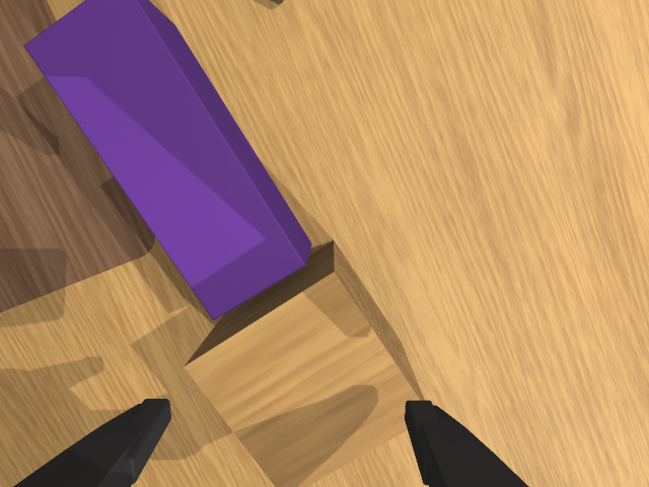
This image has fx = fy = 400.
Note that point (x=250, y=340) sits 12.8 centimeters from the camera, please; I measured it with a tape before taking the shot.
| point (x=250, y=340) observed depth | 12.8 centimeters. |
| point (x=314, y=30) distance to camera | 16.6 centimeters. |
